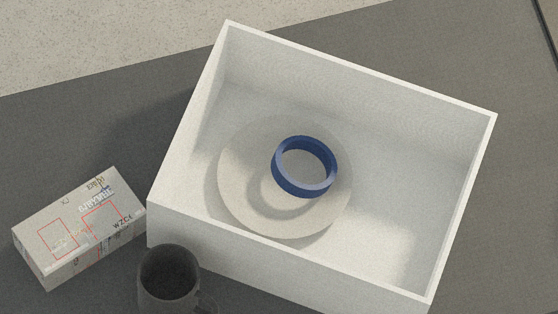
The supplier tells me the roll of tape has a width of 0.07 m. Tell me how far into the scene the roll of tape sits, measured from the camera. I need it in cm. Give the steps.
Physical size = 7.0 cm (from the question)
Edge pixels: (276, 150), (331, 183)
Size in the image = √((331 - 276)² + (183 - 150)²) = 64 px
Focal length ≈ 1640 px
Depth = focal length · physical size / size in the image = 1640 · 7.0 / 64 = 179.4 cm
